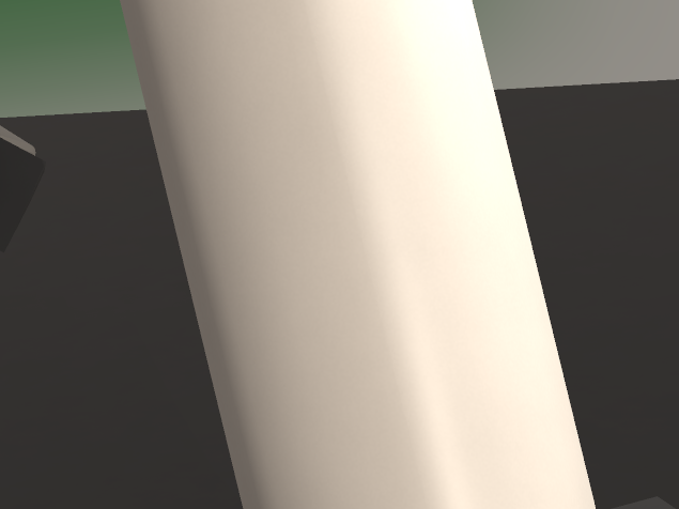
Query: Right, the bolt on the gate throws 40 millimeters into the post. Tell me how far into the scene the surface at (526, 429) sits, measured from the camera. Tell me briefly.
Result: About 651 millimeters from the camera.
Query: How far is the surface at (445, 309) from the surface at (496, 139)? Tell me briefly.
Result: I get 48 millimeters.
